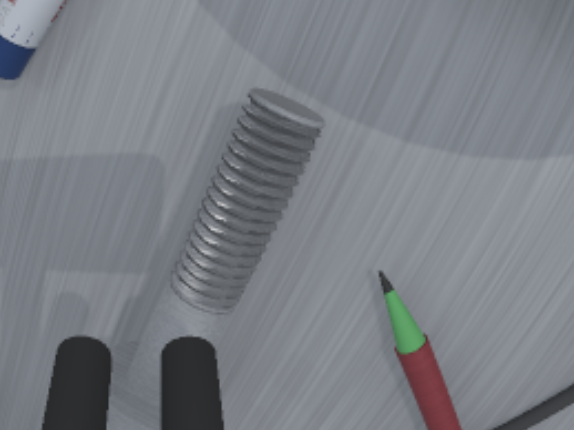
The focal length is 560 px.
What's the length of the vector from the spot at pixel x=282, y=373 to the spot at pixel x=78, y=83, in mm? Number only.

109

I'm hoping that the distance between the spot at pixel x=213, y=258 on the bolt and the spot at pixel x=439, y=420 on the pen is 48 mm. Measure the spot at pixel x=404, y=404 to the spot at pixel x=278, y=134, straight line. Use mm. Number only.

100

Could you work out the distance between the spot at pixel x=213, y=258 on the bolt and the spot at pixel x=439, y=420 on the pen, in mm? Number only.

87

